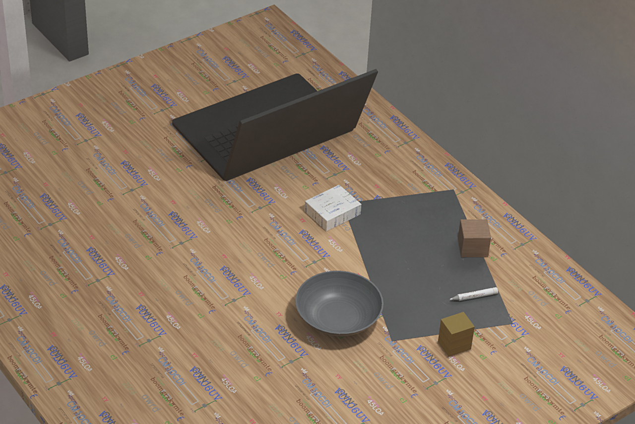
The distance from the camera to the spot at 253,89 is 3.4 m.
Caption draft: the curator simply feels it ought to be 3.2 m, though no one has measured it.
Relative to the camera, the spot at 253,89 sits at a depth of 3.4 m.
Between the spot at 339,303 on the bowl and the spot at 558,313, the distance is 0.4 m.
